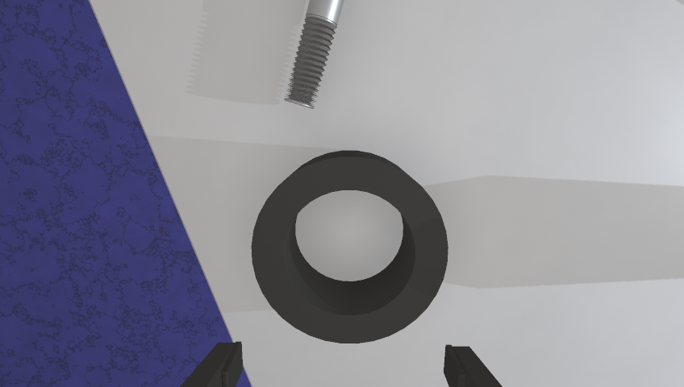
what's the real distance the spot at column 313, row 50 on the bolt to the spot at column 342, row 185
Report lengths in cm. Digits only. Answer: 8.2
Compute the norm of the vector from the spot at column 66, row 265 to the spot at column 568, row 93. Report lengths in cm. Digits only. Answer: 112.9
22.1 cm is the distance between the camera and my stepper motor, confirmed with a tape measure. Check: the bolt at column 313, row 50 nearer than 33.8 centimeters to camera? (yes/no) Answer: Yes.
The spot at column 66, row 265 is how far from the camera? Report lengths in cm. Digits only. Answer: 93.5
